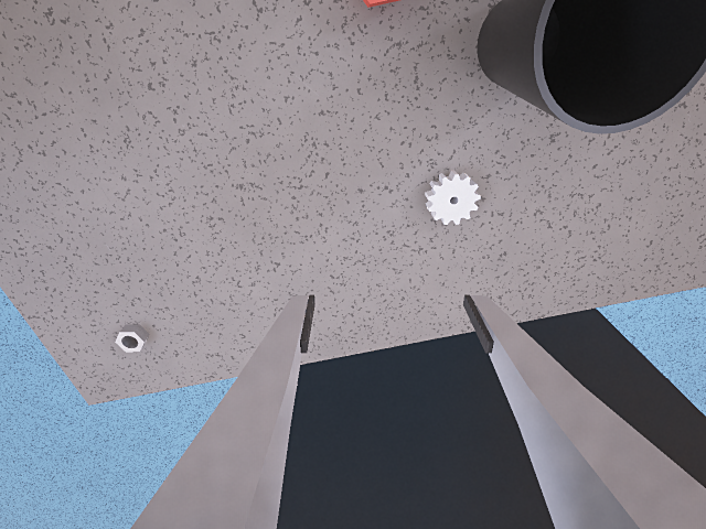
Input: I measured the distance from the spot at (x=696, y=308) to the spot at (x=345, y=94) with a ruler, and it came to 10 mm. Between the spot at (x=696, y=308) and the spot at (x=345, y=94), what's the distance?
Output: It looks closer to 1555 mm, so I'd double-check that 10 mm.
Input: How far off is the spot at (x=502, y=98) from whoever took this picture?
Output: about 245 mm
